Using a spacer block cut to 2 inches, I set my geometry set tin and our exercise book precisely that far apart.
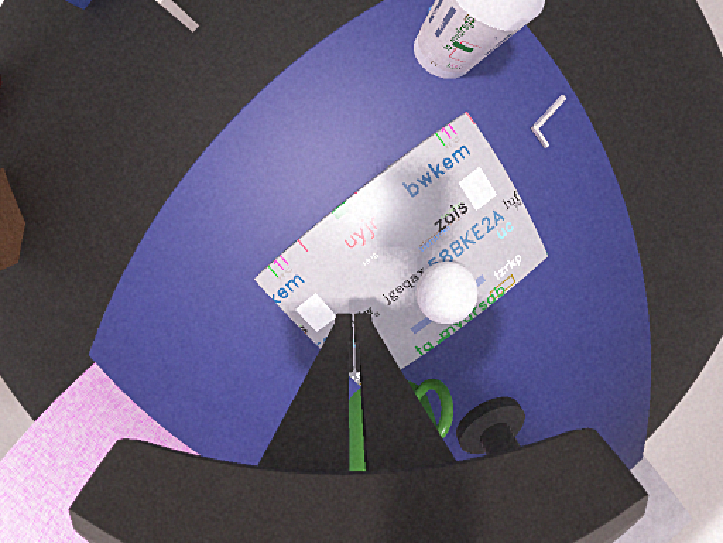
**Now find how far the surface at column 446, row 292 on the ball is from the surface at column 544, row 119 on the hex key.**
About 7 inches.

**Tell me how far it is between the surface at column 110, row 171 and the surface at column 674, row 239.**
About 123 inches.

